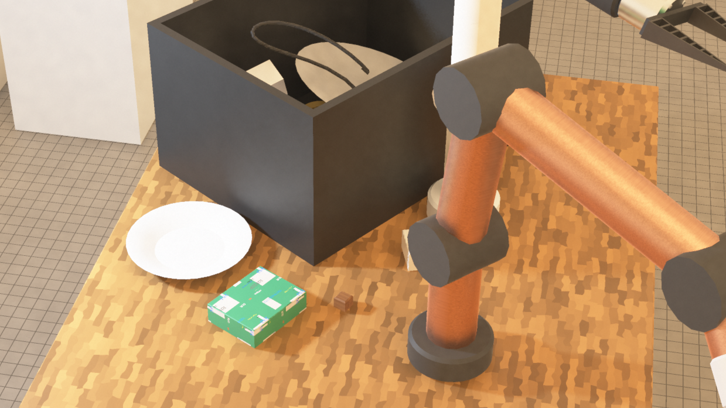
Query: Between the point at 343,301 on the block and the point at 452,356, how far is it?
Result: 0.17 metres
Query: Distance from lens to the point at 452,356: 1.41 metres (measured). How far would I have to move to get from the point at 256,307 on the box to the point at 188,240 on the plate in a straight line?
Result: 0.17 metres
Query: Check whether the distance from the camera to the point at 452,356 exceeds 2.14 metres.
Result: No
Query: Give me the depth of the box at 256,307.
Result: 1.48 metres
